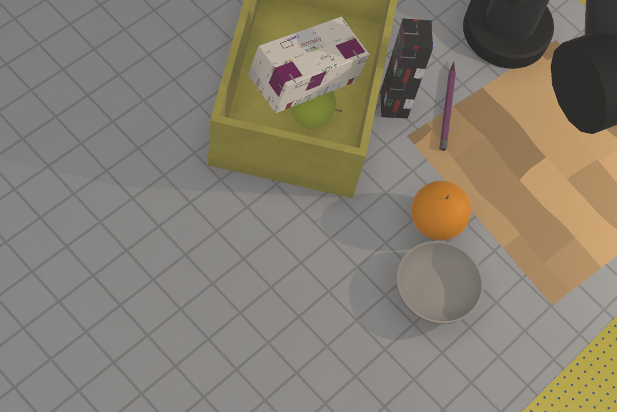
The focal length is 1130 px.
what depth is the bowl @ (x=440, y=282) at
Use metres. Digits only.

1.5

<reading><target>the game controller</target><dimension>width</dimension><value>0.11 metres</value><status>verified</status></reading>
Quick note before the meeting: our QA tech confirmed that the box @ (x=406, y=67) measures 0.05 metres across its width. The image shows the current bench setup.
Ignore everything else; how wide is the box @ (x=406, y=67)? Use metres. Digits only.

0.05

